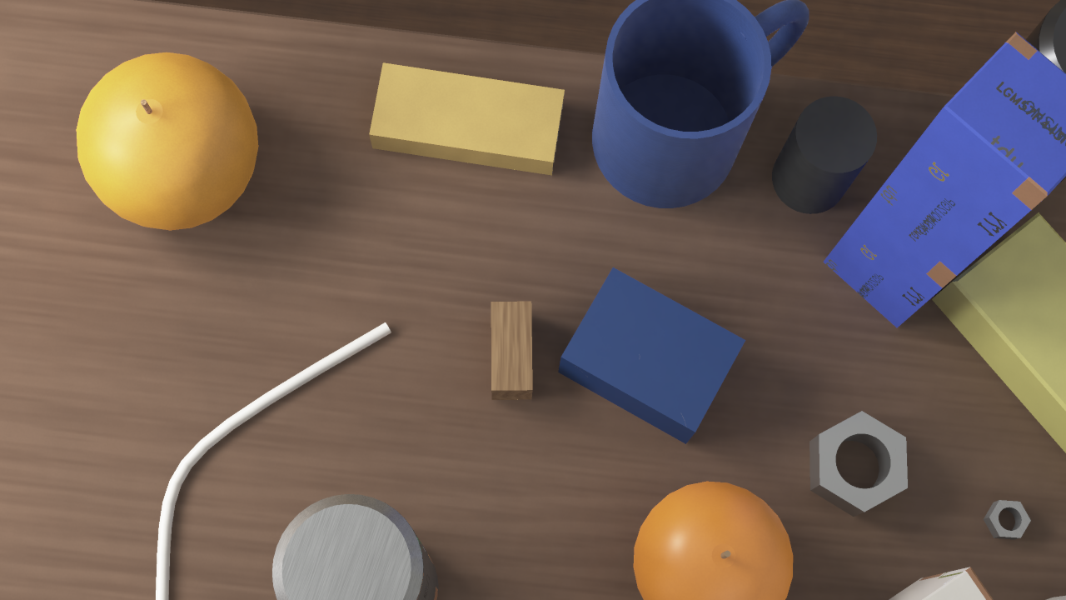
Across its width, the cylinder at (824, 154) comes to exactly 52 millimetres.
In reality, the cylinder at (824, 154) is 52 millimetres wide.
